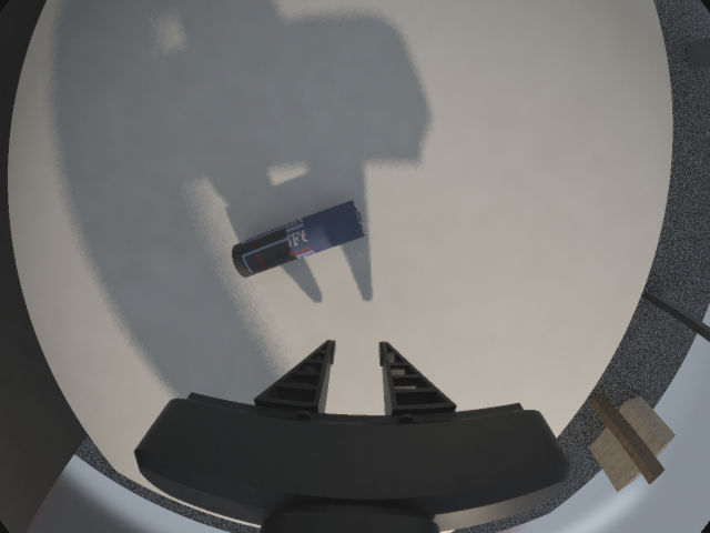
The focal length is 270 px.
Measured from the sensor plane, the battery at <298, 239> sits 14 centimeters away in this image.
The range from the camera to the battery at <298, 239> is 14 centimeters.
